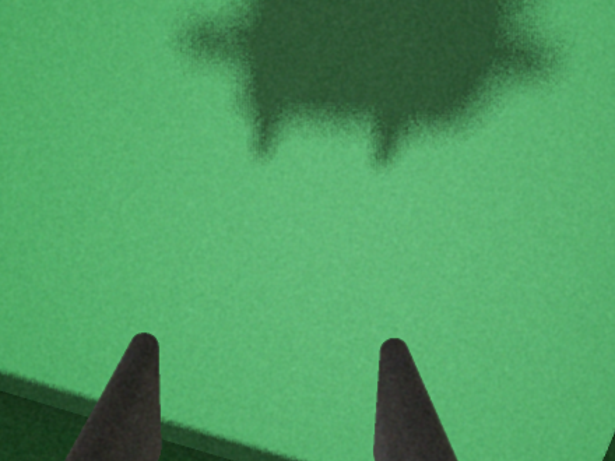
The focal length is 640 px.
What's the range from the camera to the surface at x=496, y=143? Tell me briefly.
That's 230 mm.
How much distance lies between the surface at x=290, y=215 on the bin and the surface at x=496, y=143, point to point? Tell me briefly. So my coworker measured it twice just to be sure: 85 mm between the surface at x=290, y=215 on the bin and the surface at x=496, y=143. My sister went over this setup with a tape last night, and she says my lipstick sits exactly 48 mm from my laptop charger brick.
Straight line: 85 mm.
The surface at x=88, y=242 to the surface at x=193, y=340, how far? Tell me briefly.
62 mm
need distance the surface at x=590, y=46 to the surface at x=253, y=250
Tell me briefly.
I get 149 mm.
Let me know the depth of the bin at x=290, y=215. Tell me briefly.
261 mm from the camera.
